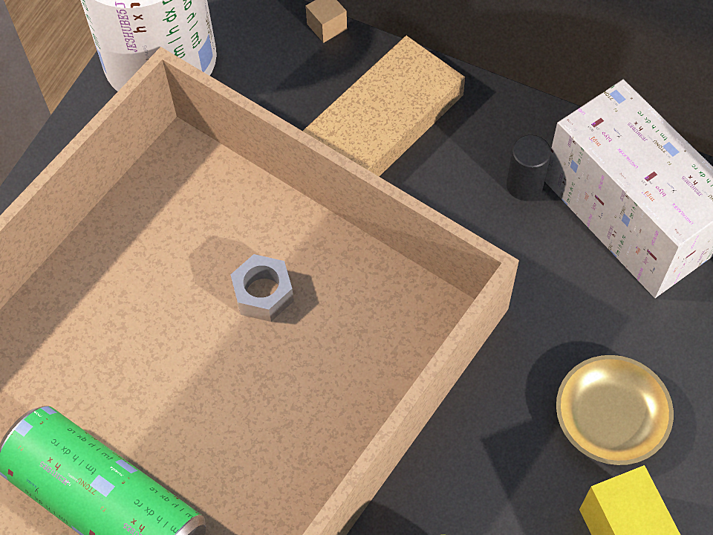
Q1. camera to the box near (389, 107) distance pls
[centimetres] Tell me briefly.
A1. About 92.5 cm.

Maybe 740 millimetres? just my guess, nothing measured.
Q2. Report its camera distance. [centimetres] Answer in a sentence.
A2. The depth is 92.5 cm.

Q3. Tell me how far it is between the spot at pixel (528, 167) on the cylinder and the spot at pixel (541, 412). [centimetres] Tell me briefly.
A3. roughly 17.1 cm

